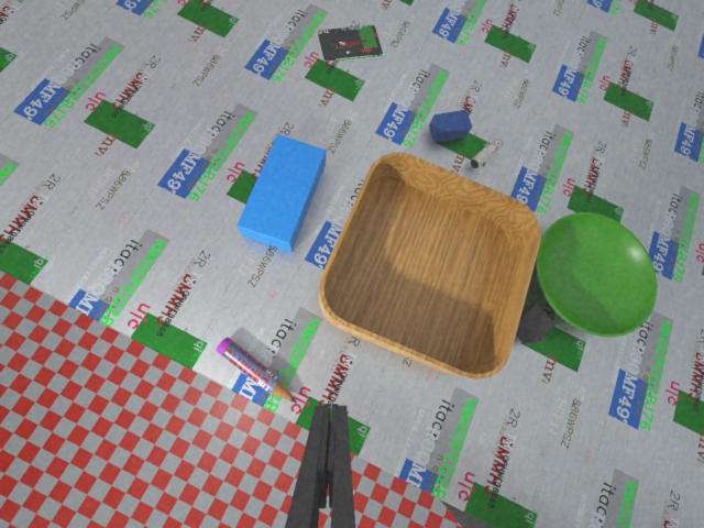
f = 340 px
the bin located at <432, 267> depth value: 40.8 cm
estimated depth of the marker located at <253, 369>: 34.6 cm
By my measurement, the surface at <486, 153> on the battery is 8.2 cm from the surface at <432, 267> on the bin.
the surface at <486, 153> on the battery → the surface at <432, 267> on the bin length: 8.2 cm
